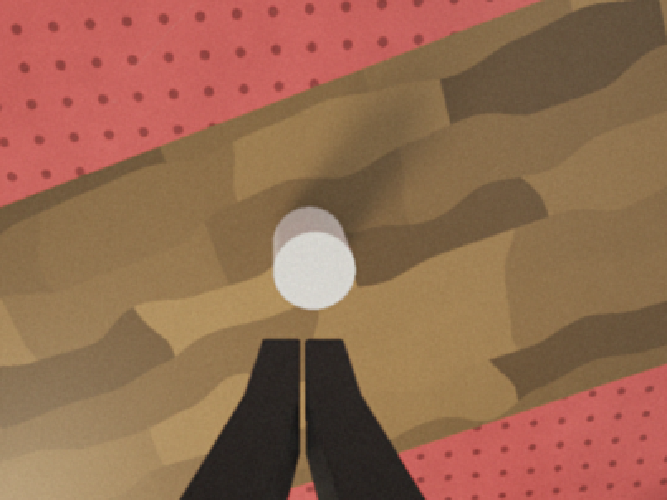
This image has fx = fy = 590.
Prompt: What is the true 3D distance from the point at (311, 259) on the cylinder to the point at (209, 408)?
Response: 179 mm

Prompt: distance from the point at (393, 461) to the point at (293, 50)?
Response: 343 mm

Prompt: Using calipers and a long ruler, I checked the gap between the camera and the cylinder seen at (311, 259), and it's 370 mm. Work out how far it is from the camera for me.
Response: 370 mm

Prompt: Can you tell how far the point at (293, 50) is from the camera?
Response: 389 mm

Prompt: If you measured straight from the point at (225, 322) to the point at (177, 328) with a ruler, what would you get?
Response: 37 mm

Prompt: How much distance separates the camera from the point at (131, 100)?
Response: 389 mm

